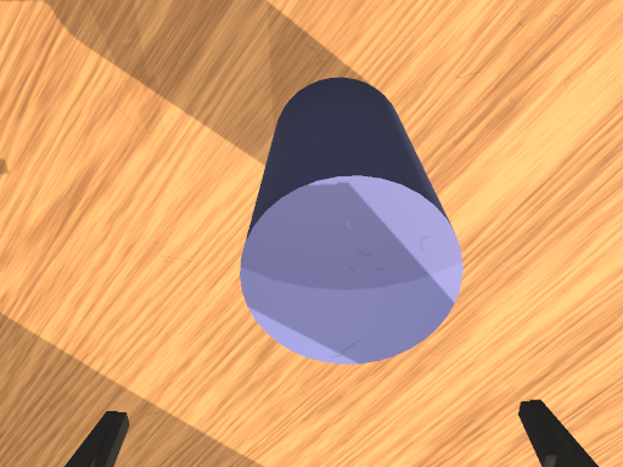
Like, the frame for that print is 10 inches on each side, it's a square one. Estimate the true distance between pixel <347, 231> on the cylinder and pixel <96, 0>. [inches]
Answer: 3.9 inches
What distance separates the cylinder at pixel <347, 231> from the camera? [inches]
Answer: 3.3 inches
